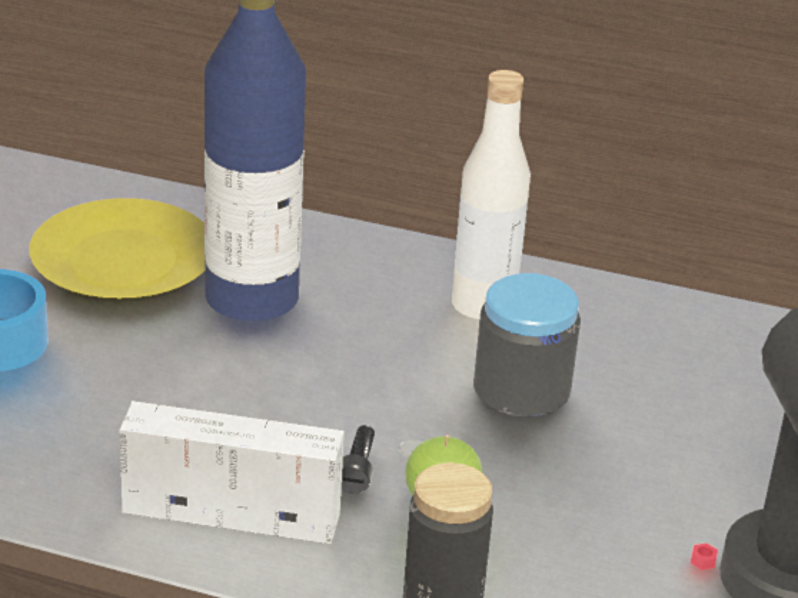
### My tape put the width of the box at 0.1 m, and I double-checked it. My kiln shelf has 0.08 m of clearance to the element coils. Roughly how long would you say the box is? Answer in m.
0.2 m

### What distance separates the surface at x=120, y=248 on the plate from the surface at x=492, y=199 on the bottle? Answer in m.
0.4 m

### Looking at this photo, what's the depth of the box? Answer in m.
1.7 m

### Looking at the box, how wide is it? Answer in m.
0.1 m

